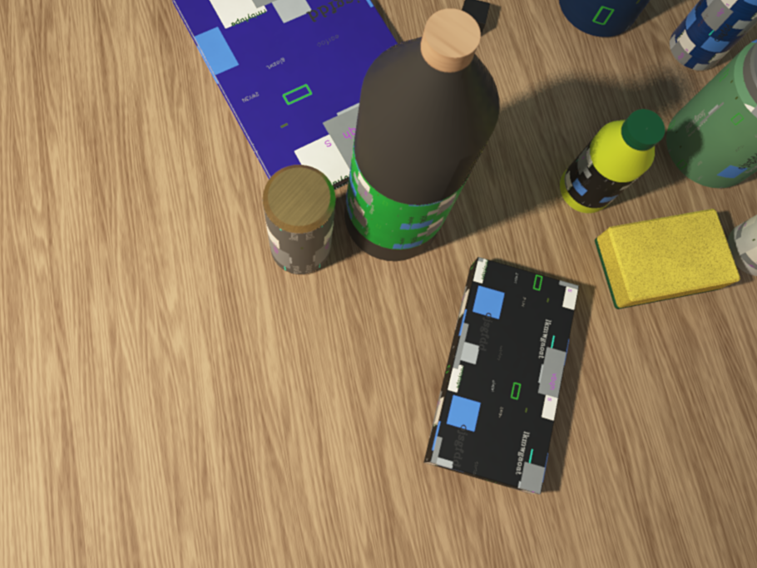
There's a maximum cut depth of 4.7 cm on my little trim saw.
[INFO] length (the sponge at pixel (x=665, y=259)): 10.9 cm
